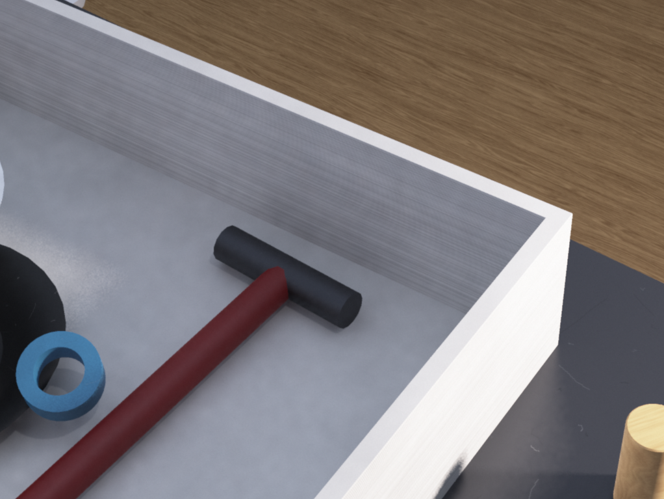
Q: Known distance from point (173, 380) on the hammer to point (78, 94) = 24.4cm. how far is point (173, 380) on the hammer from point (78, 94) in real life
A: 24.4cm.
